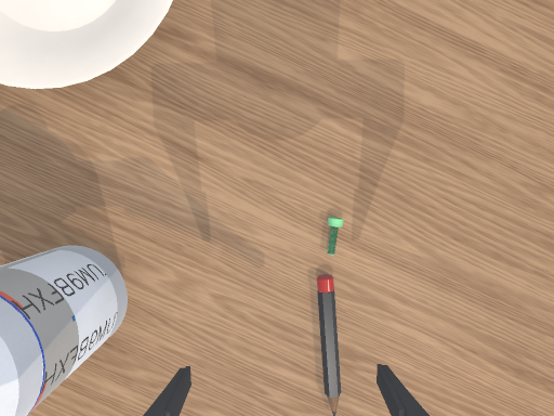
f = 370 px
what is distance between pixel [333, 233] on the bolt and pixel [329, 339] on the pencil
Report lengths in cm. 6.7
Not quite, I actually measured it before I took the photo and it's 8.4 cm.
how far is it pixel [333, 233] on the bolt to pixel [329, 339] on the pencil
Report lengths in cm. 8.4
